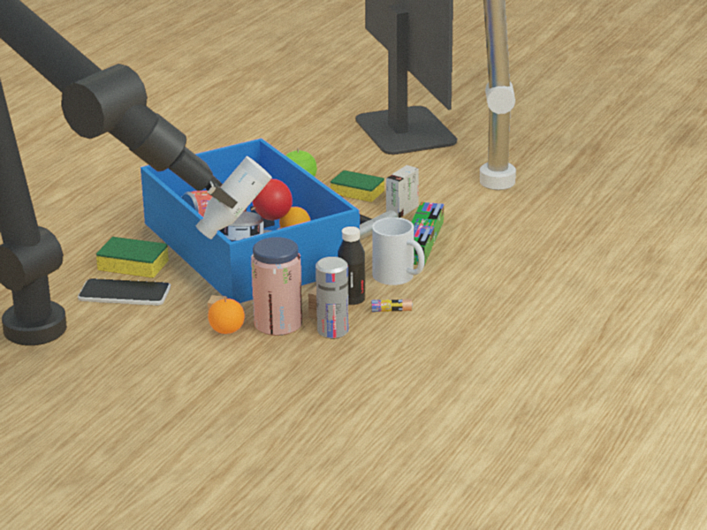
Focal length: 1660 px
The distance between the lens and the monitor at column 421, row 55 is 3.42 metres.
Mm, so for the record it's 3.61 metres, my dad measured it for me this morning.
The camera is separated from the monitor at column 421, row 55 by 3.61 metres.
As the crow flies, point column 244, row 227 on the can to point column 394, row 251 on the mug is 0.3 metres.
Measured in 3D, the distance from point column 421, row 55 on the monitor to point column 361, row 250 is 0.71 metres.
